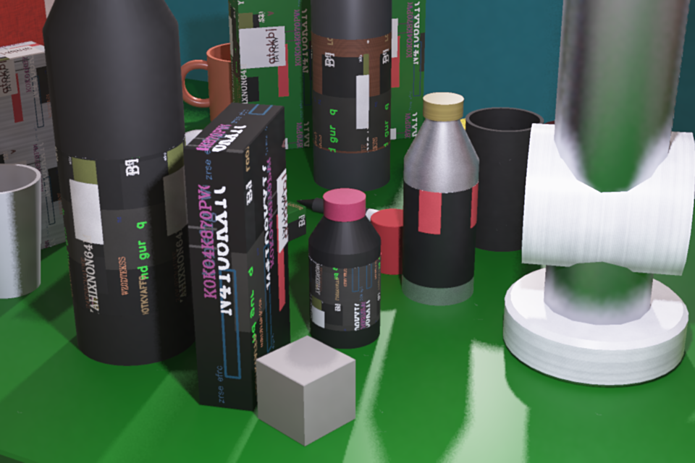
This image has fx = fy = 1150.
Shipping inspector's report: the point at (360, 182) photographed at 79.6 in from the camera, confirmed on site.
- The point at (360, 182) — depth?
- 79.6 in
